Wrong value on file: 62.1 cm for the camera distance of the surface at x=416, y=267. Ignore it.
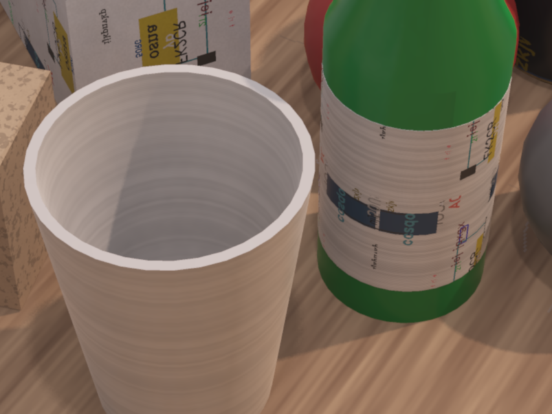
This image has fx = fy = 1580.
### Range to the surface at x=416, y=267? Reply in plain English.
Measured from the camera, the surface at x=416, y=267 is 46.2 cm away.

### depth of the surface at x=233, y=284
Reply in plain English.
Relative to the camera, the surface at x=233, y=284 sits at a depth of 38.8 cm.

